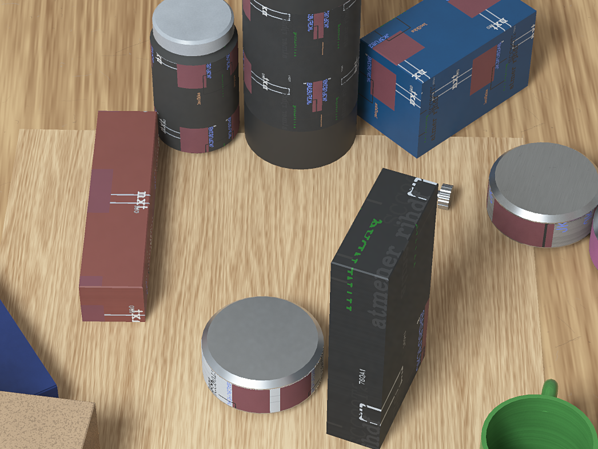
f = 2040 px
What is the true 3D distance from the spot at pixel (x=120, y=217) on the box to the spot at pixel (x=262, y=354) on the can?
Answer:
Taking depth into account, the spot at pixel (x=120, y=217) on the box and the spot at pixel (x=262, y=354) on the can are 0.17m apart.
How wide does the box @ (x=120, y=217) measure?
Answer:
The box @ (x=120, y=217) has a width of 0.05m.
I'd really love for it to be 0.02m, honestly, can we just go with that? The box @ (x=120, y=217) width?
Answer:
Measured across, the box @ (x=120, y=217) comes to 0.05m.
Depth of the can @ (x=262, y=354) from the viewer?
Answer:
The camera is separated from the can @ (x=262, y=354) by 1.4m.
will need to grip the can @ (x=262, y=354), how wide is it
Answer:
Measured across, the can @ (x=262, y=354) comes to 0.08m.
